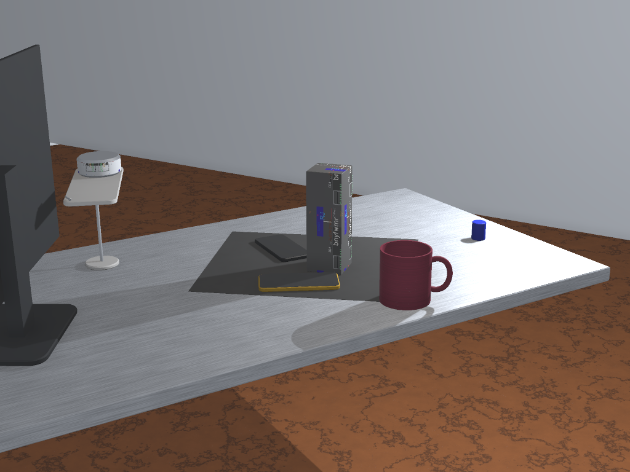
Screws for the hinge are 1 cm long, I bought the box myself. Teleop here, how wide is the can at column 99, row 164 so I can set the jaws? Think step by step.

Distance from the camera: about 176.7 cm
Edge pixels: (77, 164), (120, 164)
Size in pixels = 120 - 77 = 43 px
Focal length: about 900 px
Real size = distance from the camera * size in pixels / focal length = 176.7 * 43 / 900 = 8.4 cm
